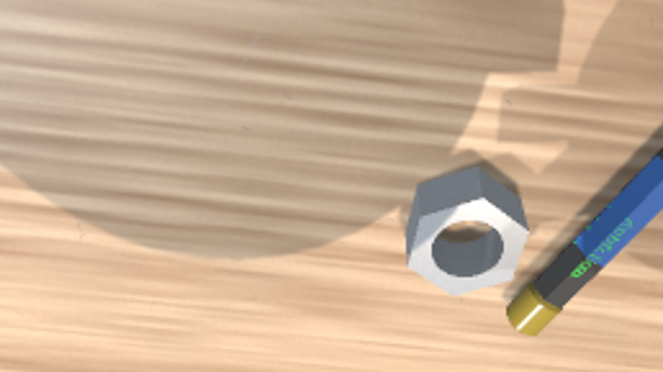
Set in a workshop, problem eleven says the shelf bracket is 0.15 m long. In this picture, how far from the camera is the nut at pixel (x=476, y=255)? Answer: It's roughly 0.166 m from the lens.
